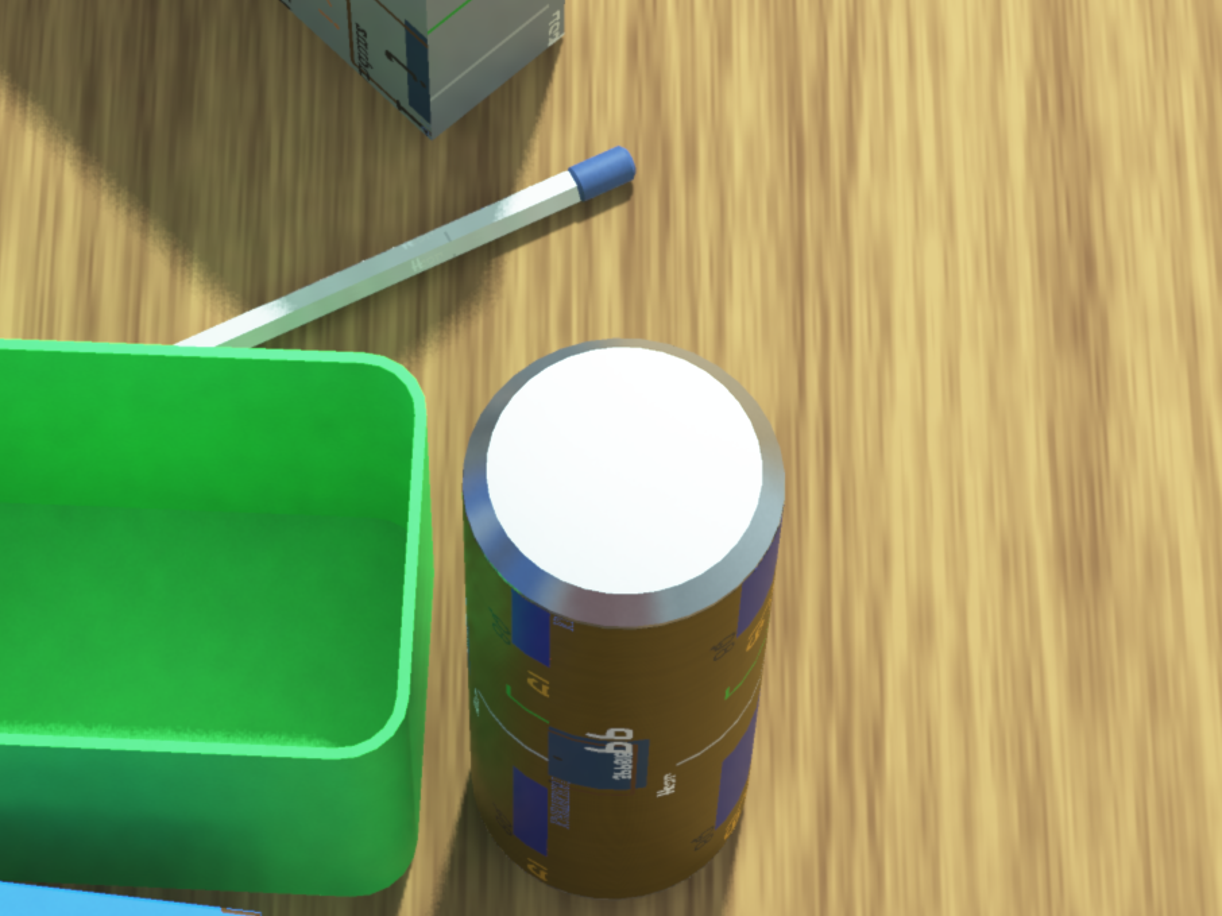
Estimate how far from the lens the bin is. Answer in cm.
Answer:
80.7 centimetres or so.
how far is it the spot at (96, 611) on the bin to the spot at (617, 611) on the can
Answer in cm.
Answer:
About 17.3 centimetres.
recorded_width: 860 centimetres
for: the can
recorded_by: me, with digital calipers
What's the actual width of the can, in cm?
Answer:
That 860 centimetres doesn't fit this picture. I'd estimate 5.1 centimetres.
